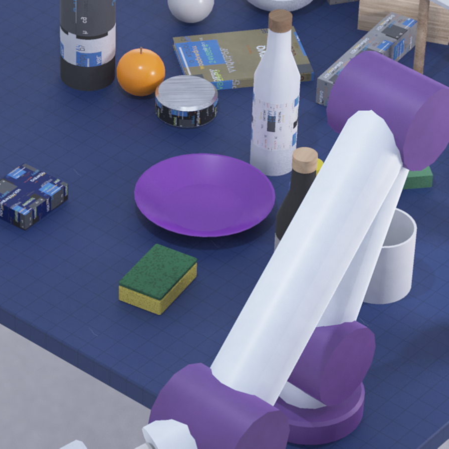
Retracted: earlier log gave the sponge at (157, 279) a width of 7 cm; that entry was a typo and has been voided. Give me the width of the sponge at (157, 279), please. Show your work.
Depth ≈ 322.3 cm
Edges: (138, 261), (177, 296)
Span in pixels = √((177 − 138)² + (296 − 261)²) = 52 px
Focal length ≈ 2600 px
Physical span = depth × span in pixels ÷ focal length = 322.3 × 52 ÷ 2600 = 6.4 cm
